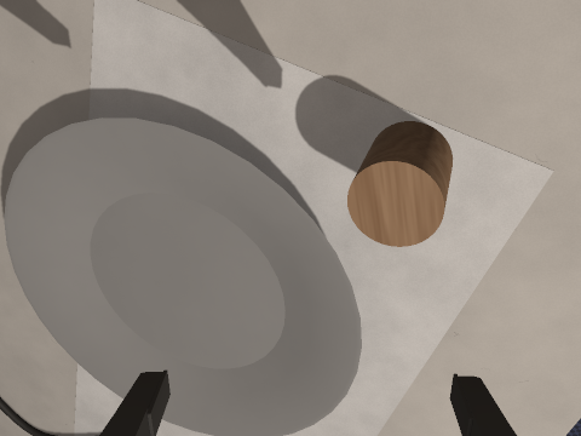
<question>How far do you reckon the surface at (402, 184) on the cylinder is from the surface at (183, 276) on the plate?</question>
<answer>roughly 18.2 cm</answer>
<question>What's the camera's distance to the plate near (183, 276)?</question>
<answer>Roughly 34 cm from the viewpoint.</answer>
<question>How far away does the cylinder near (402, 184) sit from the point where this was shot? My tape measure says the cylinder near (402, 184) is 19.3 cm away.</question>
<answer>I'll go with the given 19.3 cm.</answer>
